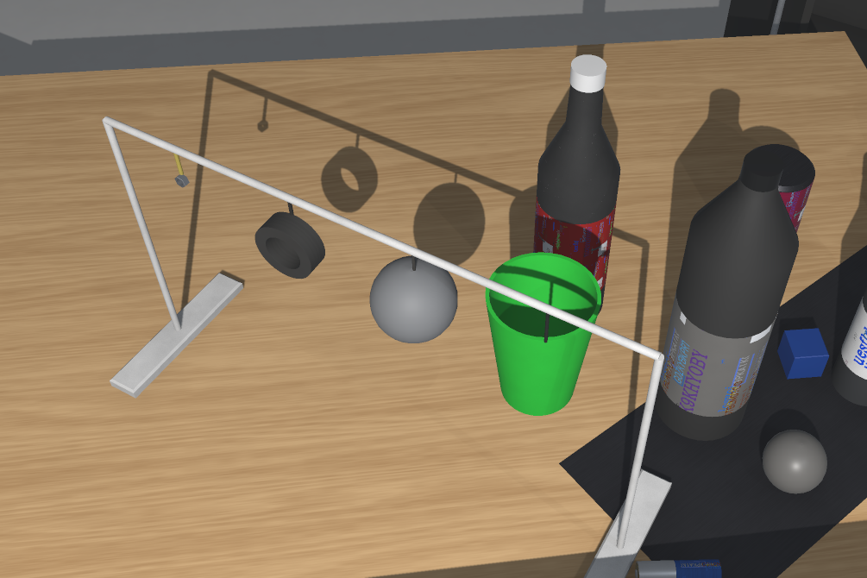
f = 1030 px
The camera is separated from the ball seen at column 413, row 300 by 29.5 inches.
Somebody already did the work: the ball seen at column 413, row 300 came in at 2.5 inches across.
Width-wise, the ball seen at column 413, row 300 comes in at 2.5 inches.
